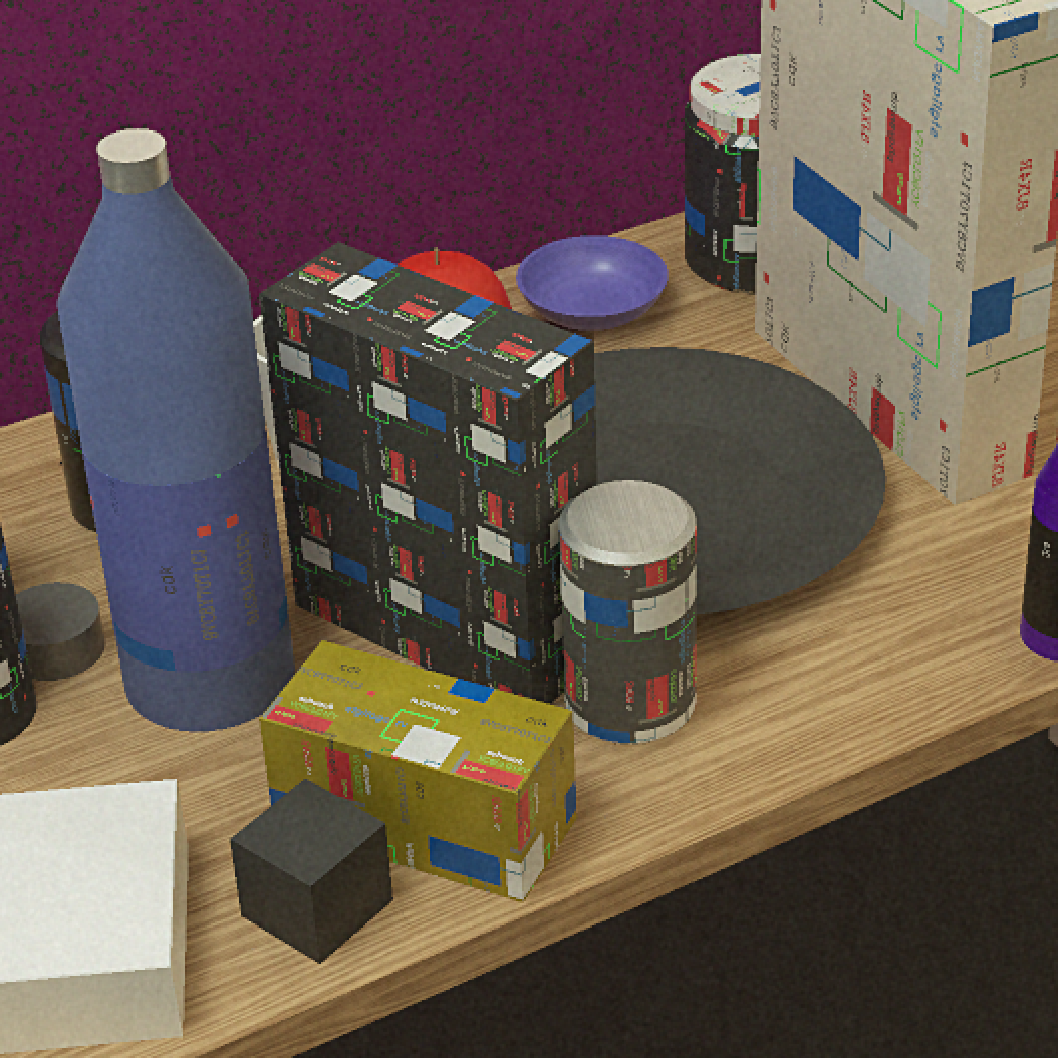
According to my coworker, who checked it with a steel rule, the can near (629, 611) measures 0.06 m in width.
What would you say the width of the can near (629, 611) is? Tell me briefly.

Based on your figure, 0.06 m.

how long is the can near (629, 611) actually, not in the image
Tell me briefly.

0.12 m end to end.

